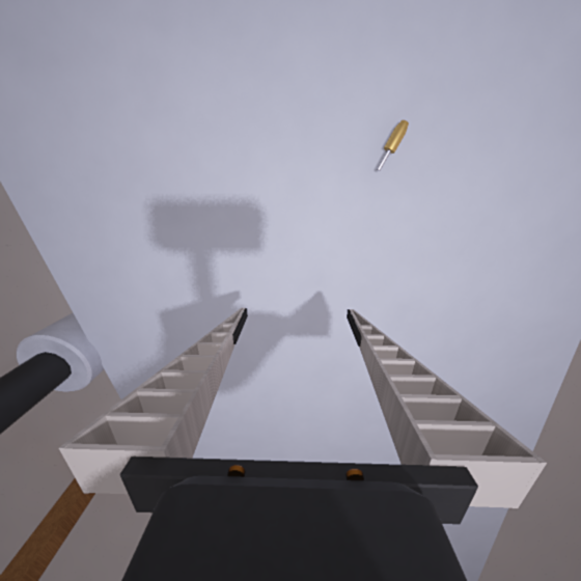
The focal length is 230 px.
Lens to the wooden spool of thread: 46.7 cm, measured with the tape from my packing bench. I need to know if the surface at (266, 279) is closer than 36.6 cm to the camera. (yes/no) yes
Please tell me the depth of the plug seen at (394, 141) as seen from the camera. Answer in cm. 20.3 cm
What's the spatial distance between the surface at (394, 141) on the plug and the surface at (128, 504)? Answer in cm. 298 cm
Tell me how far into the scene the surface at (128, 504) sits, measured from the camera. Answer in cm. 194.6 cm
